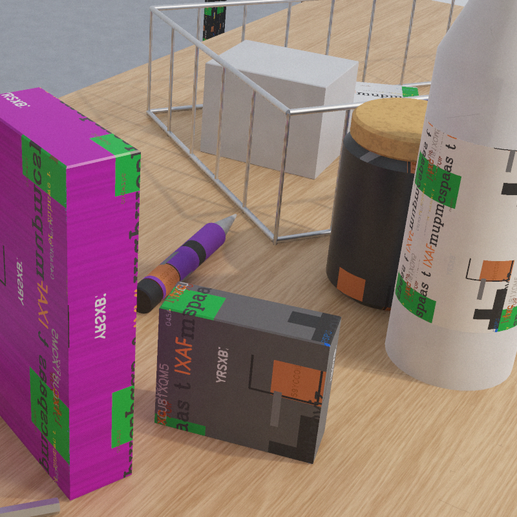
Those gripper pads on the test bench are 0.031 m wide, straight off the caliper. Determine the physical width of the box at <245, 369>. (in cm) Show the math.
Distance ~ 49.7 cm
Endpoints: (157, 353), (329, 390)
Apparent size = sqrt((329 - 157)**2 + (390 - 353)**2) = 176 px
Focal length ~ 990 px
Real size = distance * apparent size / focal length = 49.7 * 176 / 990 = 8.8 cm
